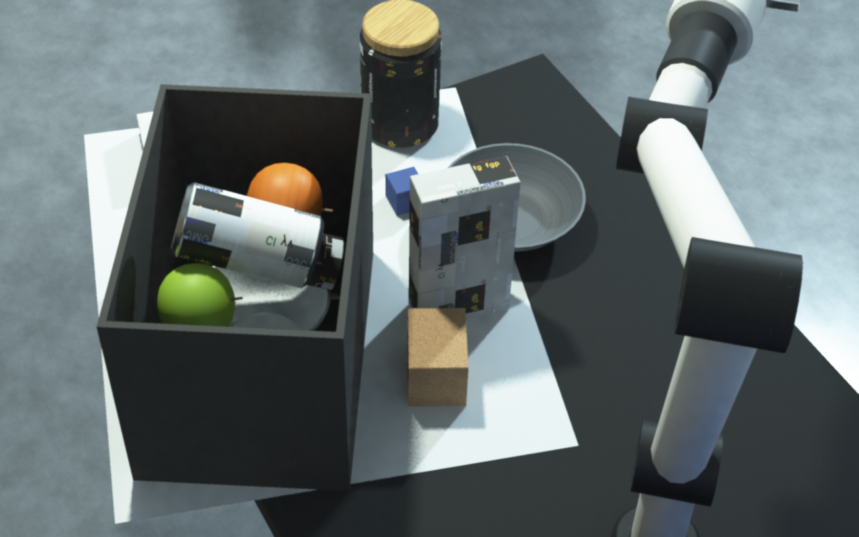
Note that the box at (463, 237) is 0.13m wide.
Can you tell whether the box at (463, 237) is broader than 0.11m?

yes

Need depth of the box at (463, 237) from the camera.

1.74m

